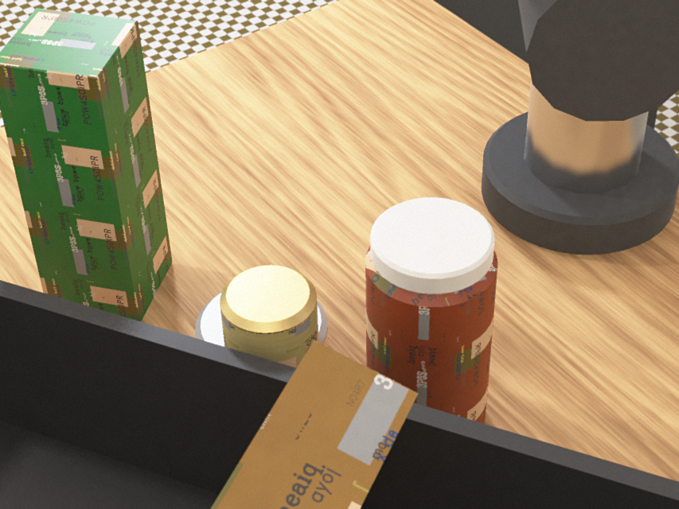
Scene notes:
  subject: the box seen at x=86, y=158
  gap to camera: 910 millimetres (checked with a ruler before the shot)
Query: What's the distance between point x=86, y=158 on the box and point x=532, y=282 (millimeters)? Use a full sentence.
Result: The 3D distance between point x=86, y=158 on the box and point x=532, y=282 comes to 367 millimetres.
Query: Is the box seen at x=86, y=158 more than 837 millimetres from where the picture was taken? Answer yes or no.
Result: Yes
